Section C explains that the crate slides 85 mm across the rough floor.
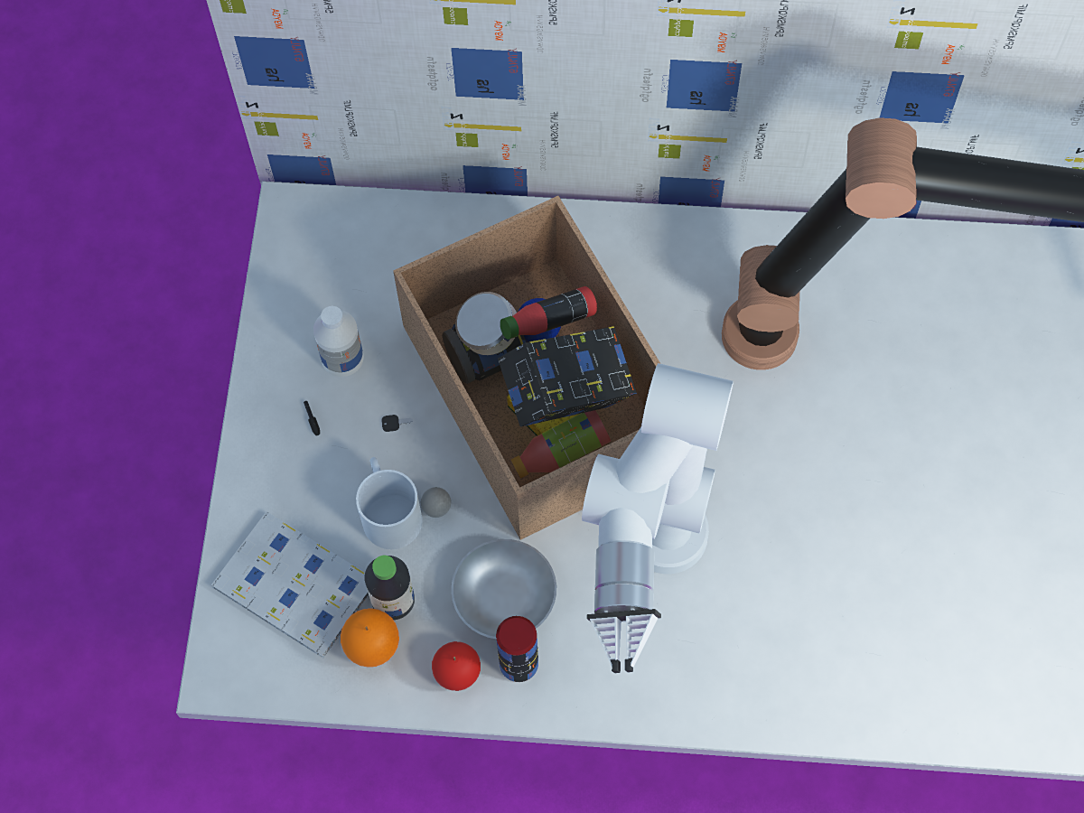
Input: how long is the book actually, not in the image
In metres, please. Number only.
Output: 0.19
